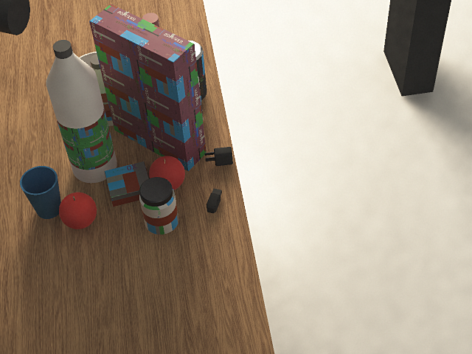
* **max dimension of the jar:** 0.11m.
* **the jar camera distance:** 1.43m.
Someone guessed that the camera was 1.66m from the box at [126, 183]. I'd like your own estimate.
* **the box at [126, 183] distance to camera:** 1.54m.
